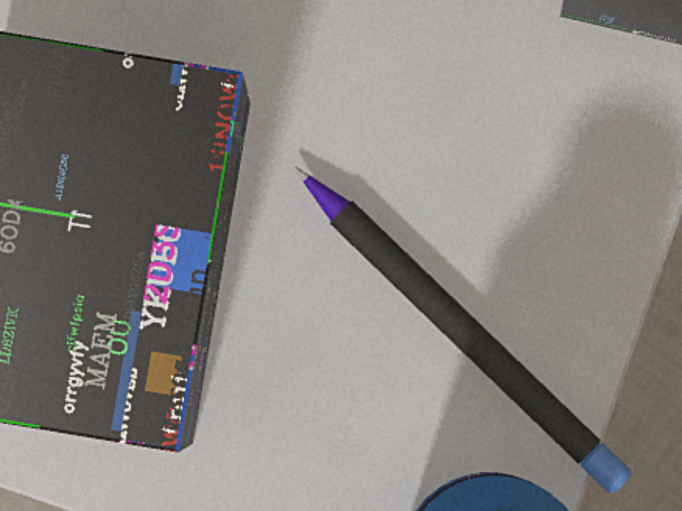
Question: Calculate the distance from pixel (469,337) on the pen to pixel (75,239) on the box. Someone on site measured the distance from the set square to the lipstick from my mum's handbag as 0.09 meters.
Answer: Around 0.18 meters.

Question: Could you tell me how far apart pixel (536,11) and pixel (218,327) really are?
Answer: Around 0.11 meters.

